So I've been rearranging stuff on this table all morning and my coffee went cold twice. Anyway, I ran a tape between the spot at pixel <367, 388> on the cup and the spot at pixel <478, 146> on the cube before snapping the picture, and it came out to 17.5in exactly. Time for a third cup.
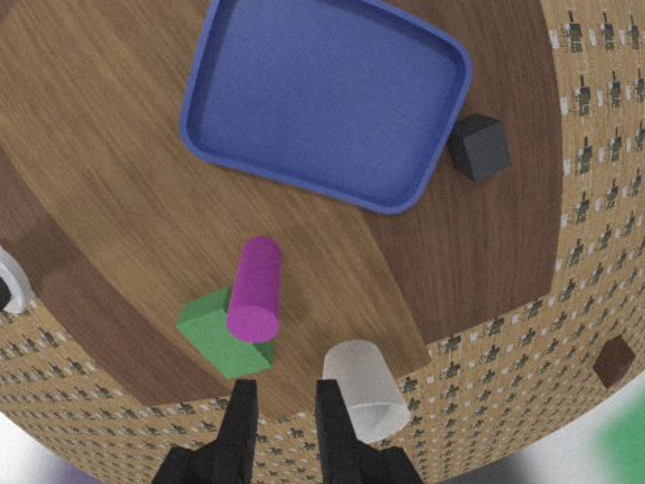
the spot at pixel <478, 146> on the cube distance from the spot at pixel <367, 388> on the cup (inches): 17.5
